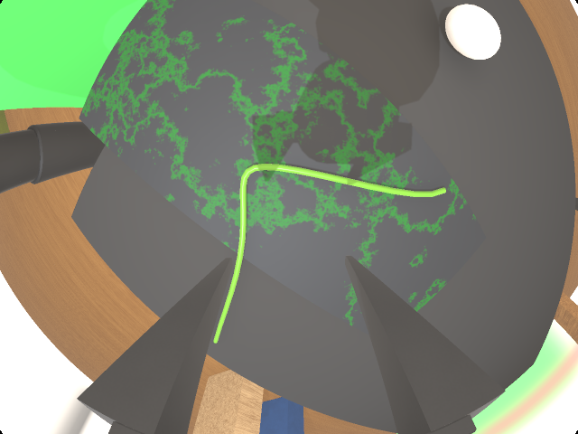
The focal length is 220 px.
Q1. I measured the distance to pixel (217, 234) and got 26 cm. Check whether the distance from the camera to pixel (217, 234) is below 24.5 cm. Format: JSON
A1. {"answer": false}

